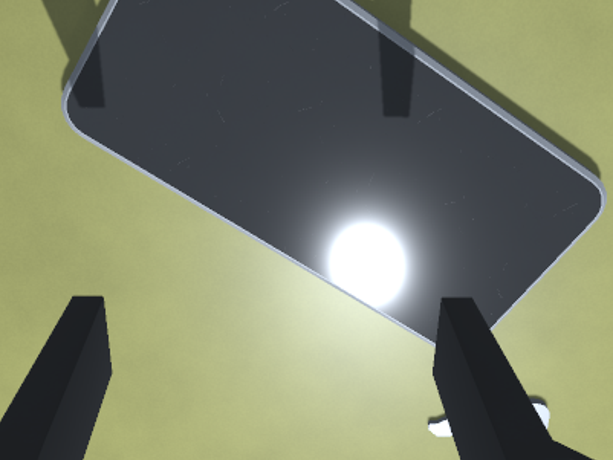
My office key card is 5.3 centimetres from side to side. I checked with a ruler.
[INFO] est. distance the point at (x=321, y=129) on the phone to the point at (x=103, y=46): 6.4 centimetres
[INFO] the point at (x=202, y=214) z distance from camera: 24 centimetres
